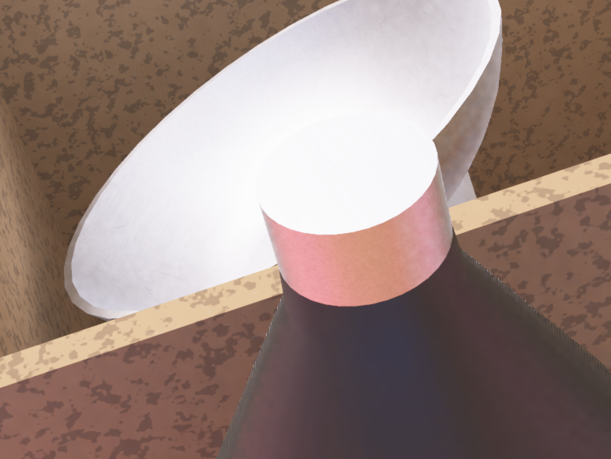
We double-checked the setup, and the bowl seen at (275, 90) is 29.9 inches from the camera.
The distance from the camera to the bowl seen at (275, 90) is 29.9 inches.
